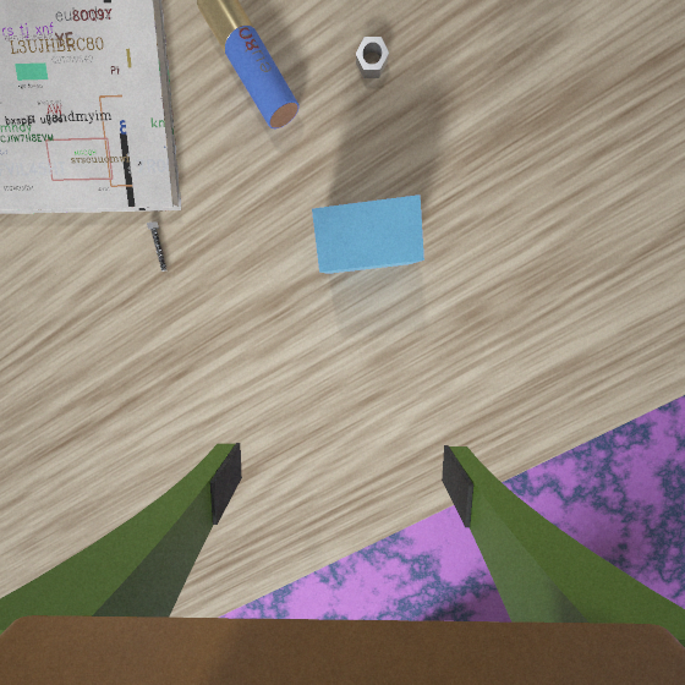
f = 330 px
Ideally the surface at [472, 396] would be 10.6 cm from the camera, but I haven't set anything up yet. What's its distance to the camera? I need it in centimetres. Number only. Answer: 22.8
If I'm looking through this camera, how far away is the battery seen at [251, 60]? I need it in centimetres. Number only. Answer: 17.8
